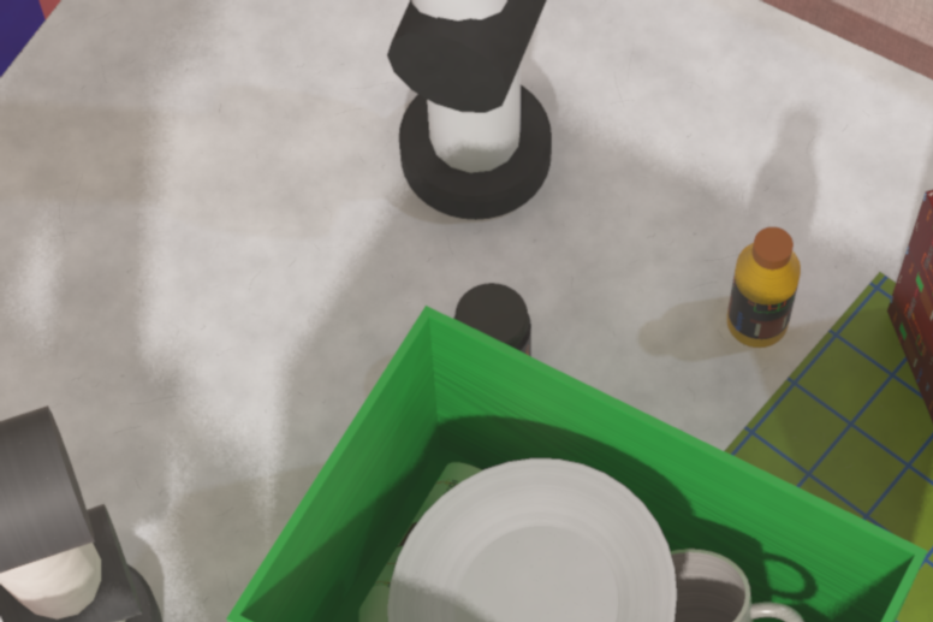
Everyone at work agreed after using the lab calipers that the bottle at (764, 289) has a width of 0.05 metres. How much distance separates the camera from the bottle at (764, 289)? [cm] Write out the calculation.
Physical size = 5.0 cm (your figure)
Edge pixels: (733, 280), (794, 293)
Size in pixels = sqrt((794 - 733)^2 + (293 - 280)^2) = 62 px
Focal length ≈ 2230 px
Distance from the camera = focal length * physical size / size in pixels = 2230 * 5.0 / 62 = 179.8 cm
